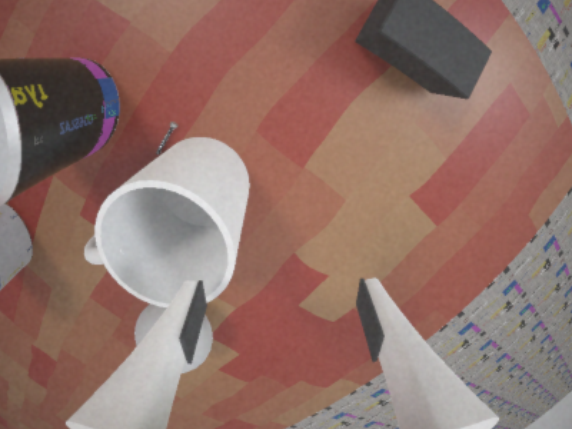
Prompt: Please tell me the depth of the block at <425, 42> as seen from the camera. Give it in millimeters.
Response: I'd say 134 millimeters.

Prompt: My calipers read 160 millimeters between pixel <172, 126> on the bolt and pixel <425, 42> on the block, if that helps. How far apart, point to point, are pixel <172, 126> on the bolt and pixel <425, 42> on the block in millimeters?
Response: 160 millimeters

